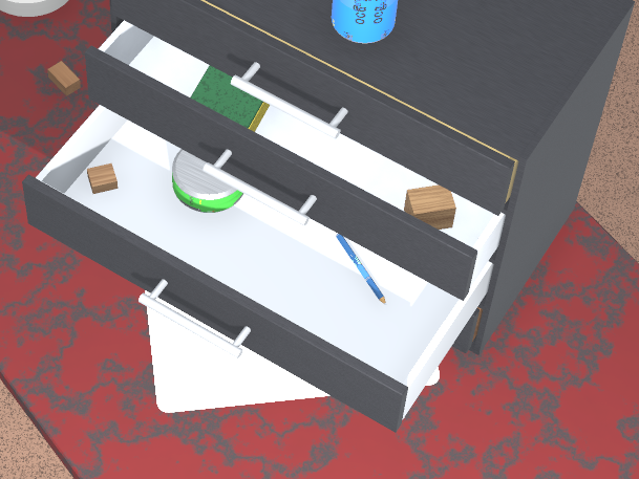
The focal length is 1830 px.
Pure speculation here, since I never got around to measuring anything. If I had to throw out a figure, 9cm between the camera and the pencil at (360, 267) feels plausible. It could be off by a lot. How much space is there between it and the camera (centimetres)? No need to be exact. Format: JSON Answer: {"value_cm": 204}
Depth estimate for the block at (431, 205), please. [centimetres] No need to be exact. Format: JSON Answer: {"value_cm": 194}
